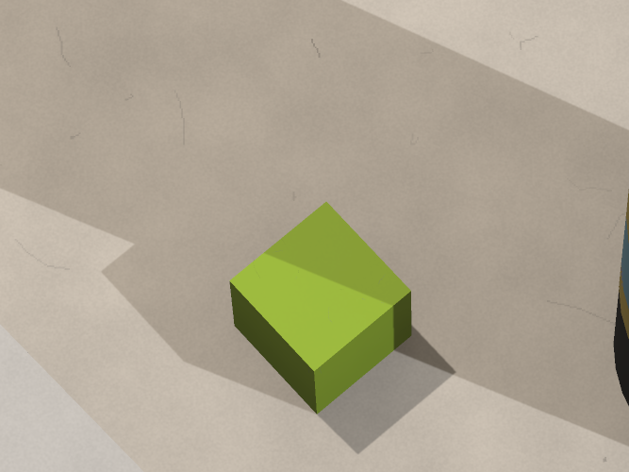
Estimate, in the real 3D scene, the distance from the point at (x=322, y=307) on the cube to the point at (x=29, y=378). Estimated: 7.7 centimeters.
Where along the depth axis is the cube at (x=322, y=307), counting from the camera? 117 centimeters or so.
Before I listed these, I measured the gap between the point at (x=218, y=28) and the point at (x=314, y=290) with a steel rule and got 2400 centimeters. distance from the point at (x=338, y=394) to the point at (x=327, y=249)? Approximately 4 centimeters.
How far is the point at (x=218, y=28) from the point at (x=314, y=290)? It looks closer to 9.3 centimeters, so I'd double-check that 2400 centimeters.
